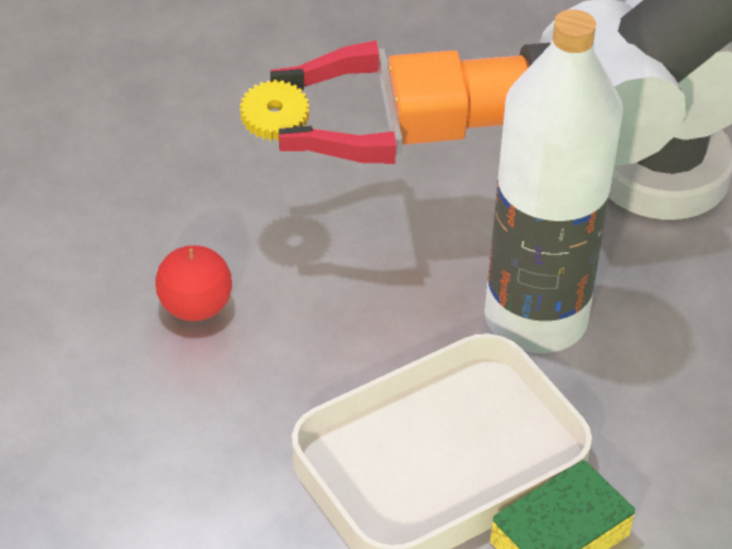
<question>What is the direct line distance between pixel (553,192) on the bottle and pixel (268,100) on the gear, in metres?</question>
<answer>Roughly 0.26 m.</answer>
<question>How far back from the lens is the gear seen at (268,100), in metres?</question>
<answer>Roughly 1.45 m.</answer>
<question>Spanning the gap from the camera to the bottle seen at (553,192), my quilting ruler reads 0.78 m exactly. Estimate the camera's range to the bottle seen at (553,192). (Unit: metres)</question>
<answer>0.78 m.</answer>
